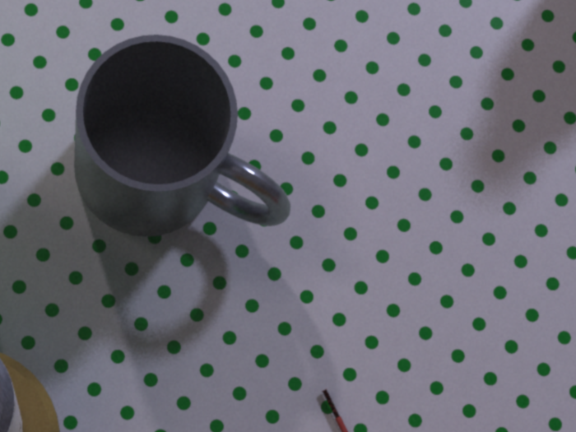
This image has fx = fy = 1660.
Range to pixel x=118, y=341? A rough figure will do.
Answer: 0.78m.
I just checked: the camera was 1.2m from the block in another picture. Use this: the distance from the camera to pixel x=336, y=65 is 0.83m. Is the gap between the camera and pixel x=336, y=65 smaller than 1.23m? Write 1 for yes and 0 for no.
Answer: 1
